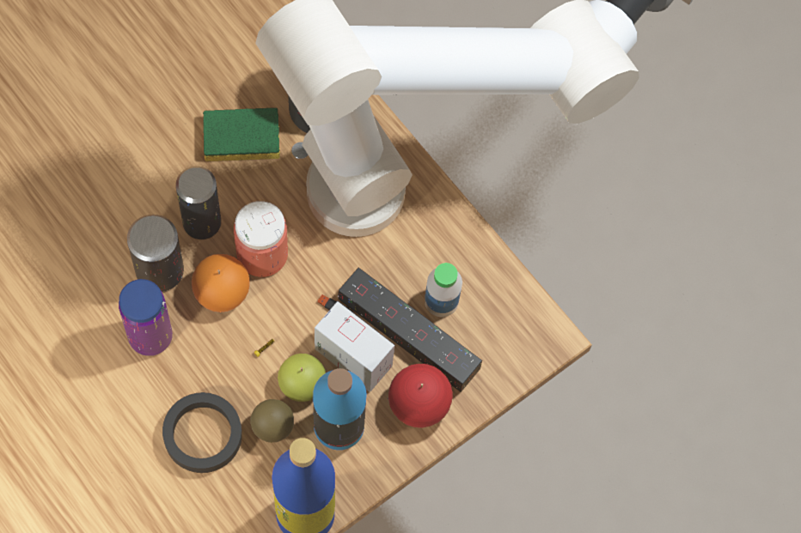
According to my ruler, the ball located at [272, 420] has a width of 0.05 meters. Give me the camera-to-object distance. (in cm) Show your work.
Real span = 5.0 cm (given)
Opposite edges: (251, 420), (293, 420)
Span in the image = 293 - 251 = 42 px
Focal length: about 1890 px
Distance from the camera = focal length * real span / span in the image = 1890 * 5.0 / 42 = 225.0 cm
